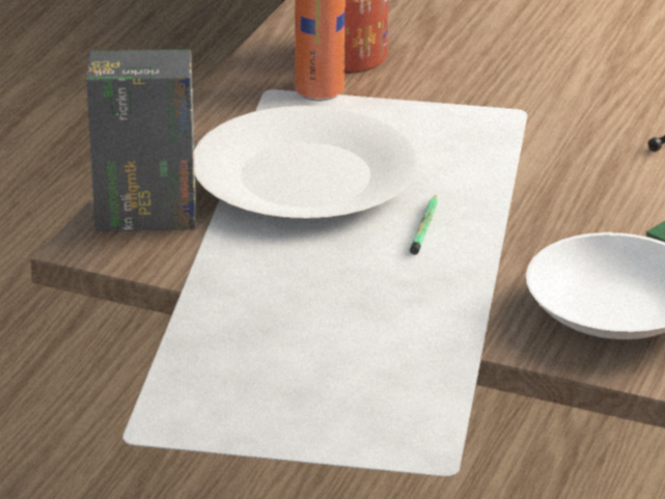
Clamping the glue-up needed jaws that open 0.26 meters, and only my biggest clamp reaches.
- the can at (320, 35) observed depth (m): 2.4
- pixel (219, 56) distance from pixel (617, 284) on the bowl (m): 2.5
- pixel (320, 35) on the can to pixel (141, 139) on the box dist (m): 0.3
